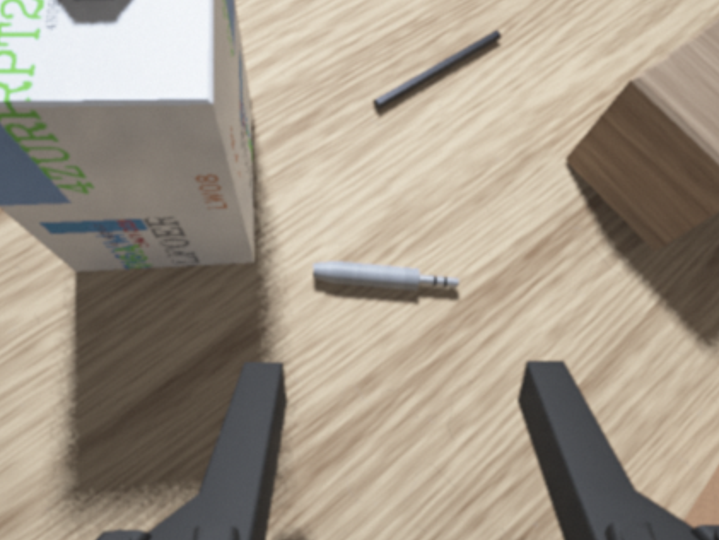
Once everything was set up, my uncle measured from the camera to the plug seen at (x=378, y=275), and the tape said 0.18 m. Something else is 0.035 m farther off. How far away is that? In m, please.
That would be 0.215 m.
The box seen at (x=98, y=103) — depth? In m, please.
Depth: 0.102 m.
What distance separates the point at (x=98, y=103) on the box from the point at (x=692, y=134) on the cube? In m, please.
I get 0.164 m.
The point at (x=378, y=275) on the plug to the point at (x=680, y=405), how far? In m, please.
I get 0.114 m.
